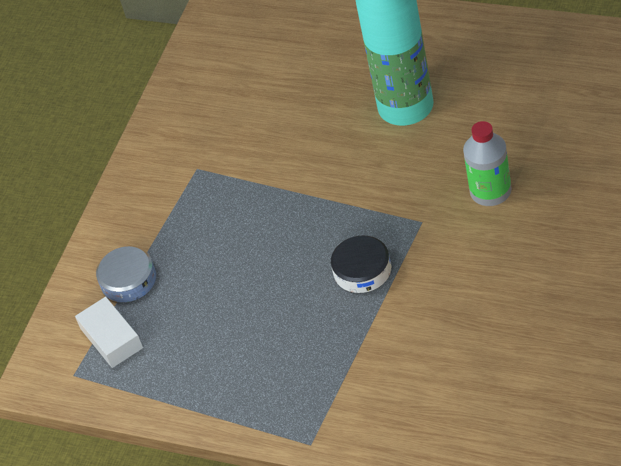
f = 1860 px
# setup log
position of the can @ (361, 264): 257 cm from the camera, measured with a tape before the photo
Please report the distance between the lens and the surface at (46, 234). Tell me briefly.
393 cm.
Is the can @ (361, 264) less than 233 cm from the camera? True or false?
false
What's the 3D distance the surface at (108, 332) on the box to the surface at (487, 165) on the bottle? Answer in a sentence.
I get 57 cm.
